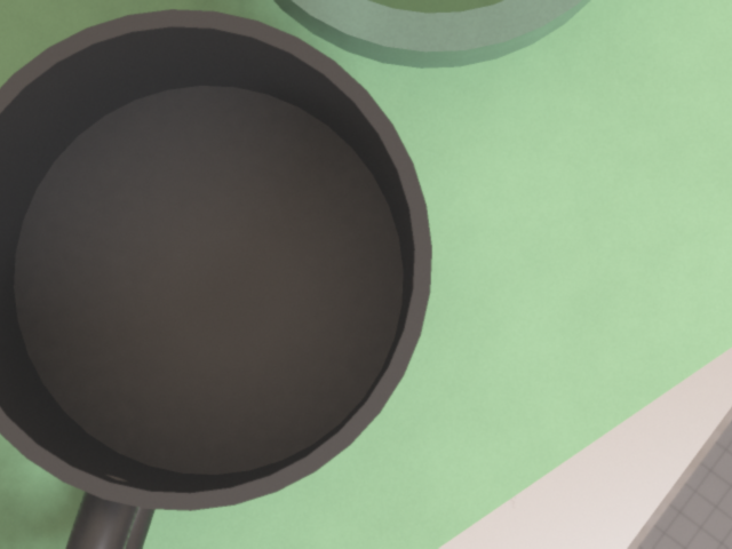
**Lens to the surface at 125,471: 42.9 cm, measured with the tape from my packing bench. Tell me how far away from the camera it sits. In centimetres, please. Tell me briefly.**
You said it's 42.9 centimeters.

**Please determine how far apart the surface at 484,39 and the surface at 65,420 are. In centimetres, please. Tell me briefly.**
Straight line: 11.2 centimeters.

